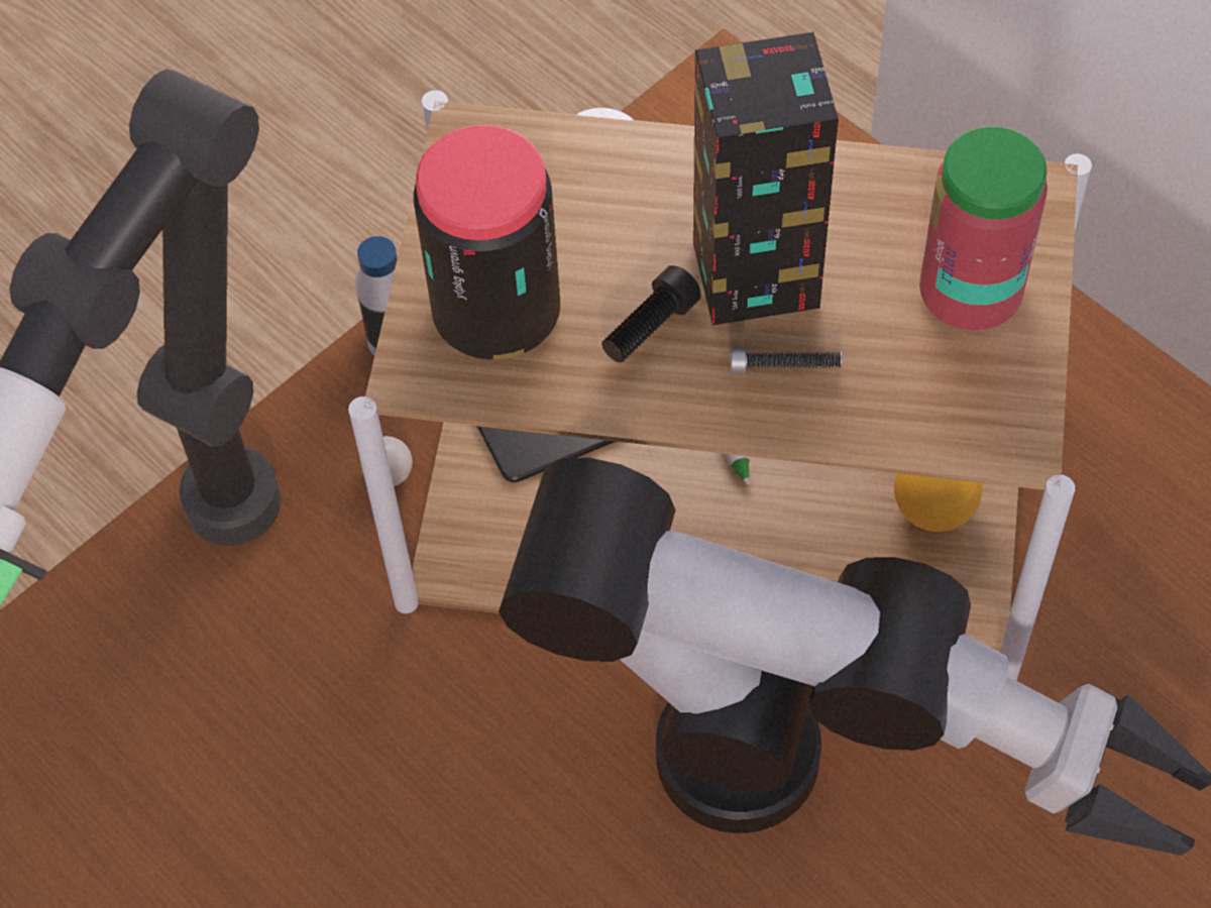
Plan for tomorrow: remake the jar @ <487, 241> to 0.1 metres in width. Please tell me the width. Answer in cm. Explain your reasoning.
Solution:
Depth ≈ 142.9 cm
Edges: (422, 253), (554, 231)
Apparent span = √((554 - 422)² + (253 - 231)²) = 134 px
Focal length ≈ 2290 px
True span = depth × apparent span / focal length = 142.9 × 134 / 2290 = 8.4 cm
